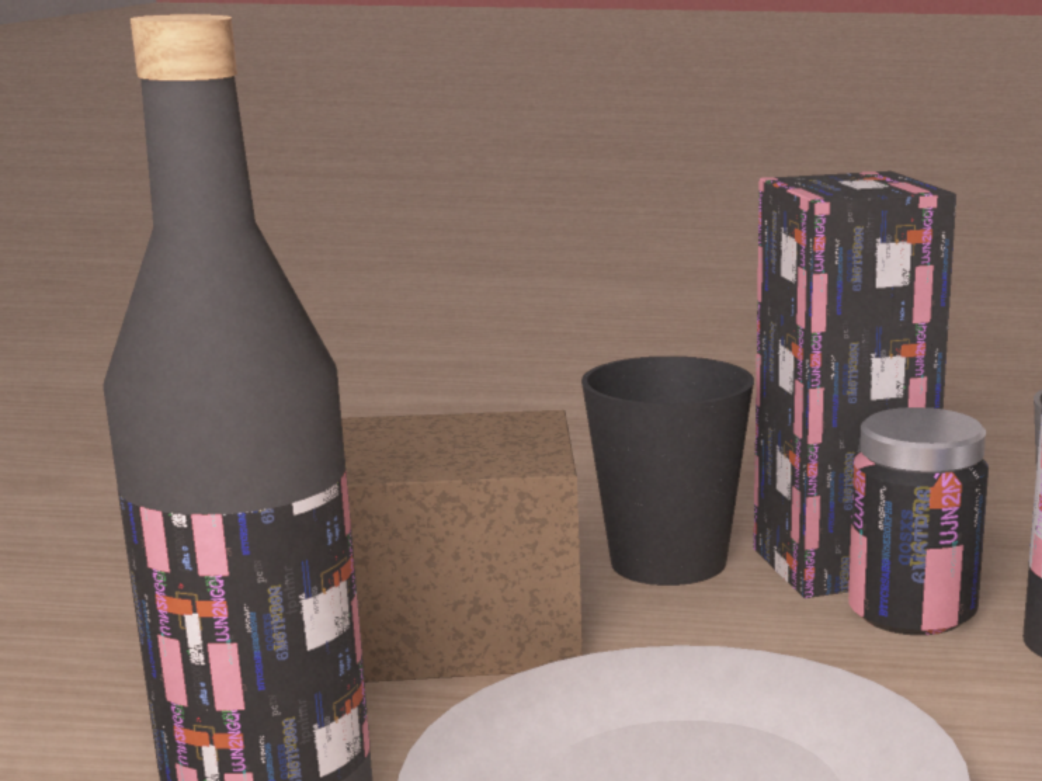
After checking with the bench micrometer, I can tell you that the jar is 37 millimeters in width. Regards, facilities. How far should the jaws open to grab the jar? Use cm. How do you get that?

True size ≈ 3.7 cm (your figure)
Answer: 3.7 cm
